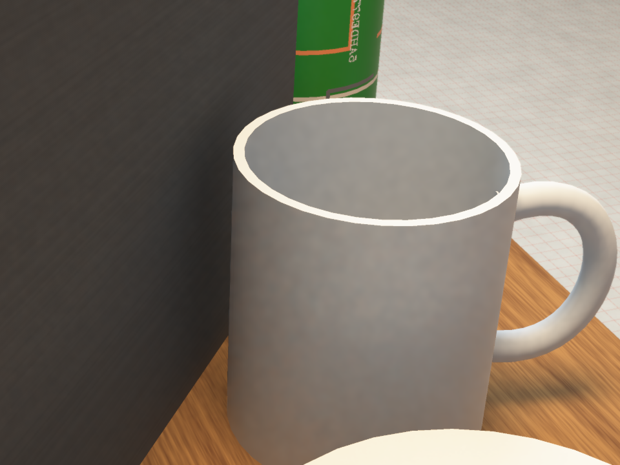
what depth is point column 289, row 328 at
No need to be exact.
32 cm
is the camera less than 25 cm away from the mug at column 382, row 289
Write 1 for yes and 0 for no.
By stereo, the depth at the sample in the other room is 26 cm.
0
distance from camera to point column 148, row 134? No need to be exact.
30 cm
